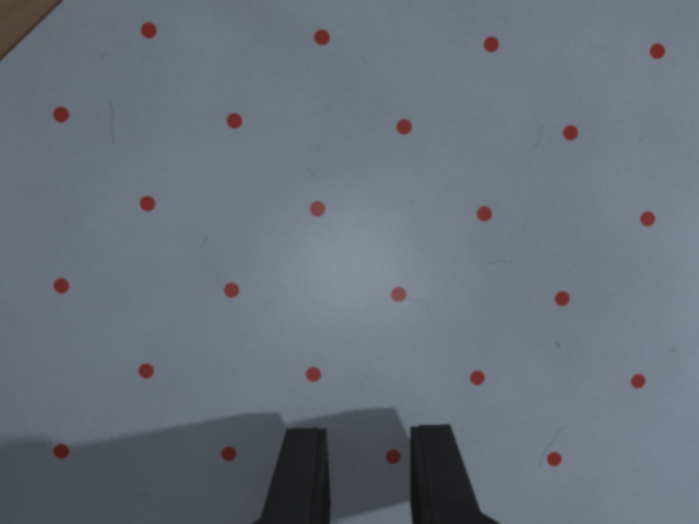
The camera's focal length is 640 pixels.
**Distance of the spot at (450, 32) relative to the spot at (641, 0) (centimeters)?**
4 cm

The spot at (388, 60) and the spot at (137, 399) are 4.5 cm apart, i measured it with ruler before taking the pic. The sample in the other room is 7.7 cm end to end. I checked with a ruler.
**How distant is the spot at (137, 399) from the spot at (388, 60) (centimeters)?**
4.5 cm

